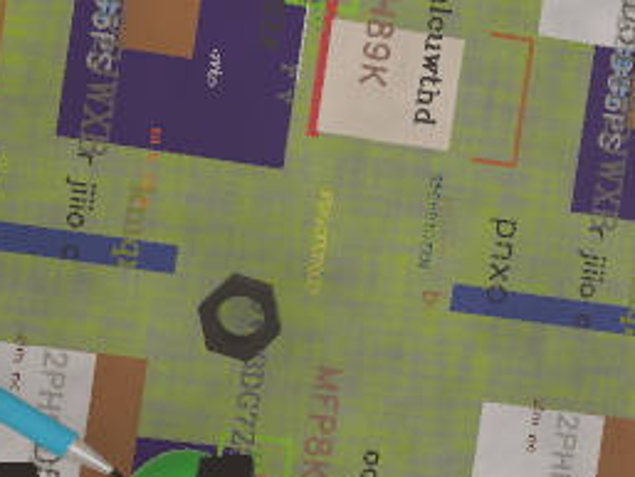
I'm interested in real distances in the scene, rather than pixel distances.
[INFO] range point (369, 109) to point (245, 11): 71 mm
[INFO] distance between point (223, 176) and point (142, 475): 127 mm
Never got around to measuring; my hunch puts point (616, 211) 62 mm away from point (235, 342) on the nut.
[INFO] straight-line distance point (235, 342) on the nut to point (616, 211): 185 mm
